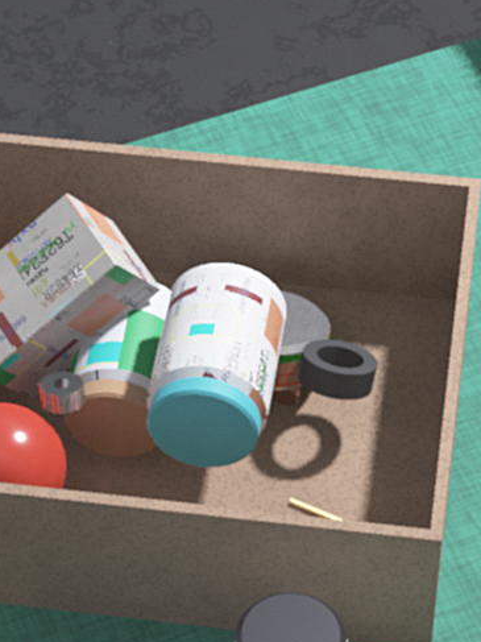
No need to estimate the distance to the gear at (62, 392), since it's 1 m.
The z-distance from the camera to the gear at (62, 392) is 1 m.
